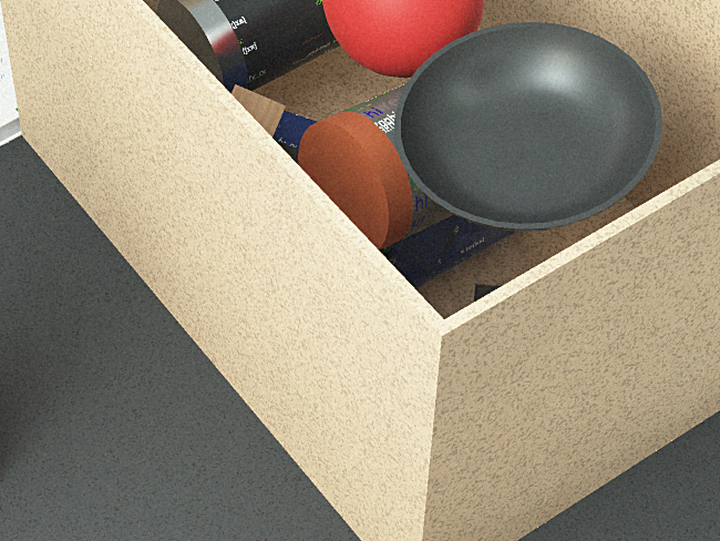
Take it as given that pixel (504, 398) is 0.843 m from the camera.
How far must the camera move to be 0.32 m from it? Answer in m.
That would be 0.523 m.

